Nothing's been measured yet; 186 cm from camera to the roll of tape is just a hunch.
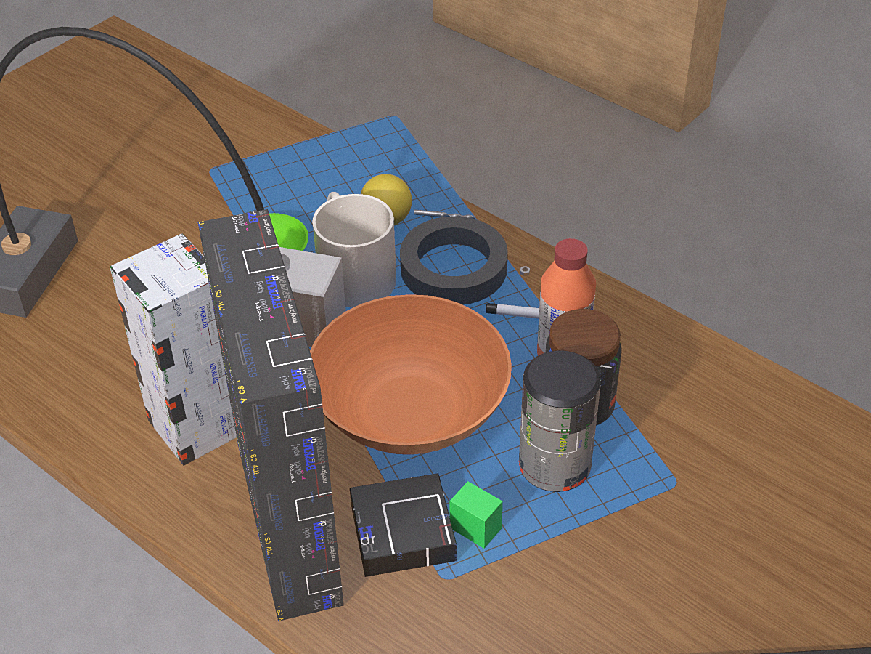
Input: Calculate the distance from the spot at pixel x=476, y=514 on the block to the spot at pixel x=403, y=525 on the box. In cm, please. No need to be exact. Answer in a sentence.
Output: The 3D distance between the spot at pixel x=476, y=514 on the block and the spot at pixel x=403, y=525 on the box comes to 6 cm.
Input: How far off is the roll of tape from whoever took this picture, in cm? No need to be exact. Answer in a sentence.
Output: The distance from the camera to the roll of tape is 143 cm.
